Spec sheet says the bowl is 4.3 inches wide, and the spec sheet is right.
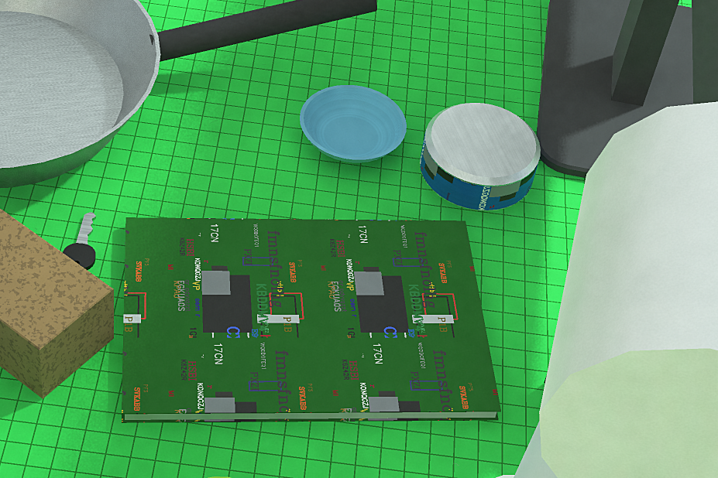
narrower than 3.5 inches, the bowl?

no

